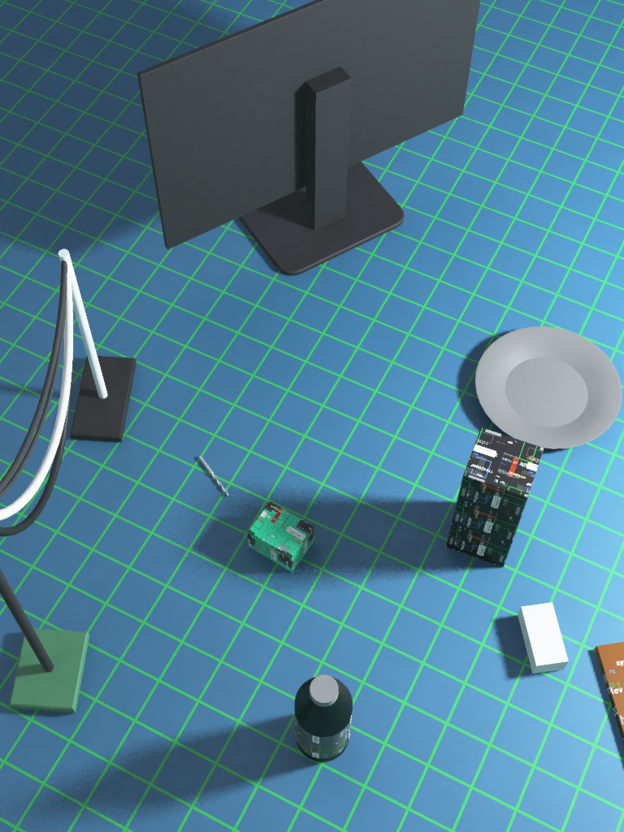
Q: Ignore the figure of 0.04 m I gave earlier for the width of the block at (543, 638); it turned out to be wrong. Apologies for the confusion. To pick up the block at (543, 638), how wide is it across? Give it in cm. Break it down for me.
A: Distance from the camera ~ 137.7 cm
Opposite edges: (525, 642), (560, 633)
Span in pixels = sqrt((560 - 525)**2 + (642 - 633)**2) = 36 px
Focal length ~ 1150 px
True span = distance from the camera * span in pixels / focal length = 137.7 * 36 / 1150 = 4.3 cm
